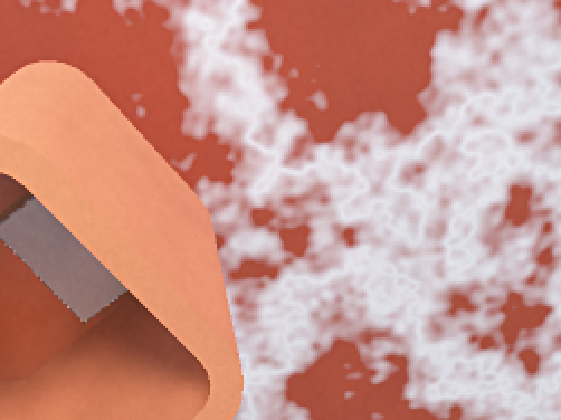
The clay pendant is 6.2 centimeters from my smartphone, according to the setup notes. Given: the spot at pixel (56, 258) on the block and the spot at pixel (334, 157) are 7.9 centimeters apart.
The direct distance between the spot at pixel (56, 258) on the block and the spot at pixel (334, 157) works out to 7.9 centimeters.
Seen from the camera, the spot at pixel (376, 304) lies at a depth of 20.8 centimeters.
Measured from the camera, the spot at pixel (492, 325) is 21.7 centimeters away.
